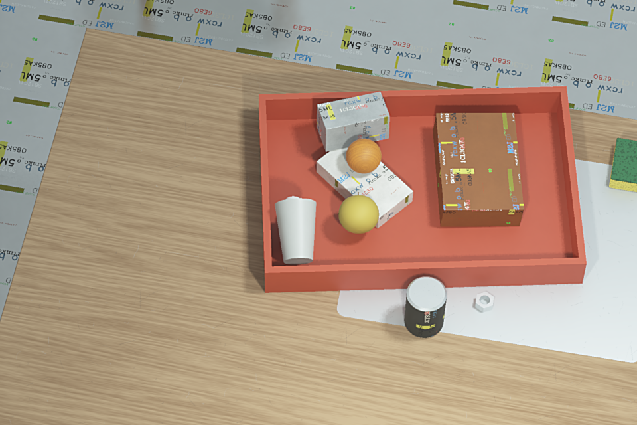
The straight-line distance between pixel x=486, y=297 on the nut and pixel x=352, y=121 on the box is 0.4 m.
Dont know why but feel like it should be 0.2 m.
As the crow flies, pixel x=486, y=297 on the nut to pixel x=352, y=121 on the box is 0.4 m.
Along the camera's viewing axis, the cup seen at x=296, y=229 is 4.6 m out.
